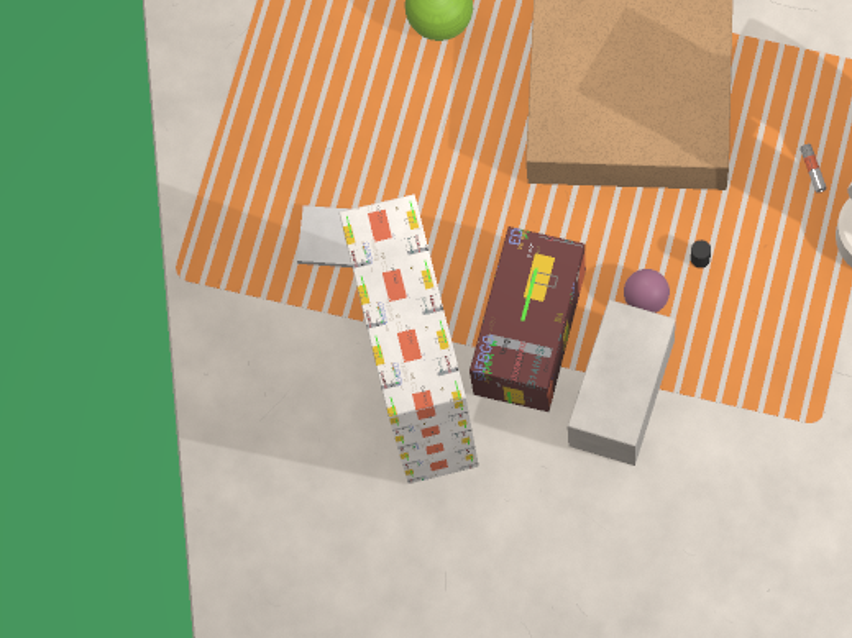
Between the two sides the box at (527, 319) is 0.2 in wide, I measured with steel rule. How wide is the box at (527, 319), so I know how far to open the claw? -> That 0.2 in doesn't fit this picture. I'd estimate 0.2 ft.
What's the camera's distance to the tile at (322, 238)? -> 7.6 ft or so.
